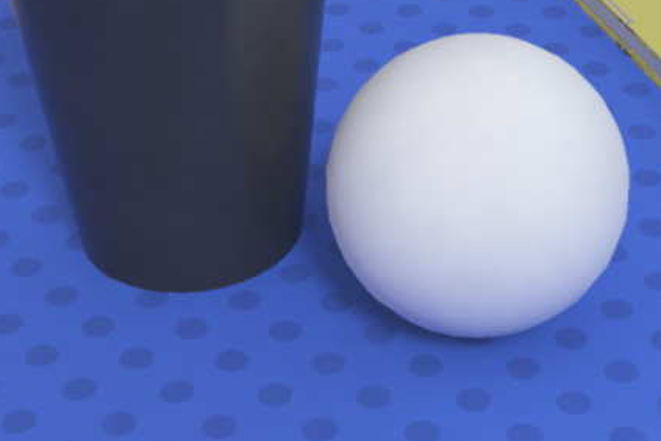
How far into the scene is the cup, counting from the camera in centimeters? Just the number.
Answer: 36.3
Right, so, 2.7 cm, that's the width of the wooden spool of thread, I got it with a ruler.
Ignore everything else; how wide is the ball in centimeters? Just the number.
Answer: 6.4
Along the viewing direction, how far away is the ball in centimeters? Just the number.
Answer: 35.5
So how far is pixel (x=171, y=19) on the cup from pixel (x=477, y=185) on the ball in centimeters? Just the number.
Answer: 7.2
